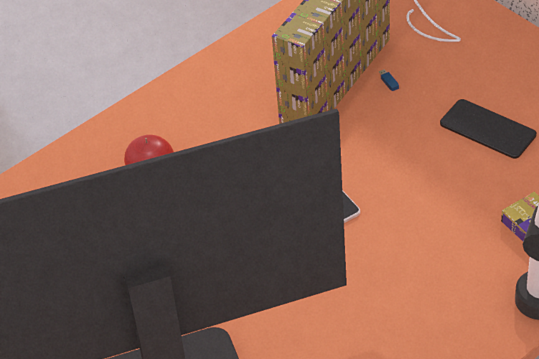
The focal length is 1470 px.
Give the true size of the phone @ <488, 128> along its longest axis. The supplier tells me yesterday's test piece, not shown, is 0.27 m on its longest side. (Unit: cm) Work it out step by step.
Depth ≈ 245.7 cm
Edges: (449, 111), (528, 146)
Size in pixels = sqrt((528 - 449)^2 + (146 - 111)^2) = 86 px
Physical size = depth * size in pixels / focal length = 245.7 * 86 / 1470 = 14.4 cm
